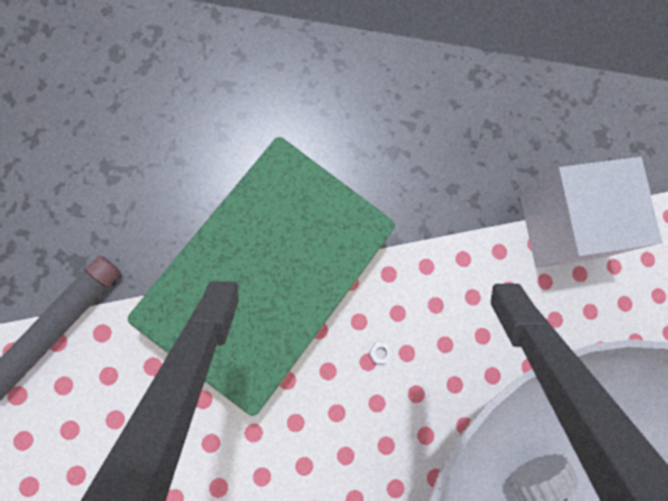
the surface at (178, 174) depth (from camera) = 278 mm.
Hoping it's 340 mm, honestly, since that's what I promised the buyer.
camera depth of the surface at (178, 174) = 278 mm.
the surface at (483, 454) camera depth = 254 mm.
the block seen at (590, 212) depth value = 253 mm.
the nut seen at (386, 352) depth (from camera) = 271 mm.
